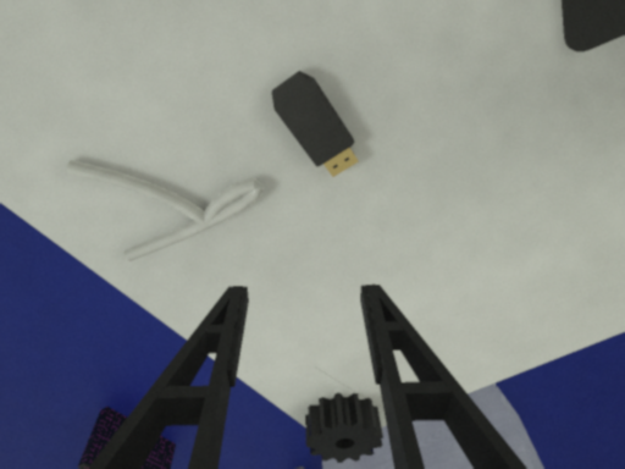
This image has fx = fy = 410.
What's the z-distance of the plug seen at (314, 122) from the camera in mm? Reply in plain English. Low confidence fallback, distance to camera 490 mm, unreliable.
Seen from the camera, the plug seen at (314, 122) lies at a depth of 175 mm.

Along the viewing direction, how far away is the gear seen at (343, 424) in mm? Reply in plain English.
Seen from the camera, the gear seen at (343, 424) lies at a depth of 284 mm.

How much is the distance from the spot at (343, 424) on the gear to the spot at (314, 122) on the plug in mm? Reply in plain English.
The direct distance between the spot at (343, 424) on the gear and the spot at (314, 122) on the plug works out to 211 mm.

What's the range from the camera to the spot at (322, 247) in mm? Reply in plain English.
The camera is separated from the spot at (322, 247) by 223 mm.

